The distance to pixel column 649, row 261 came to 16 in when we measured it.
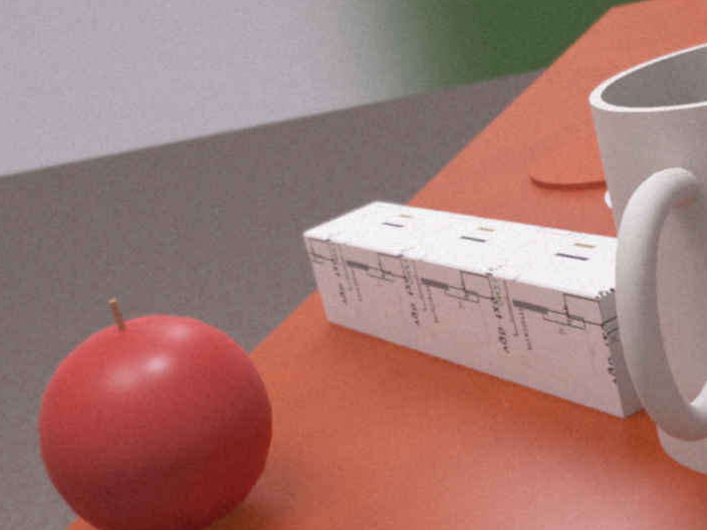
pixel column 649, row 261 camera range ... 16 in
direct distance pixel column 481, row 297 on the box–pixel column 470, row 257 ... 1 in
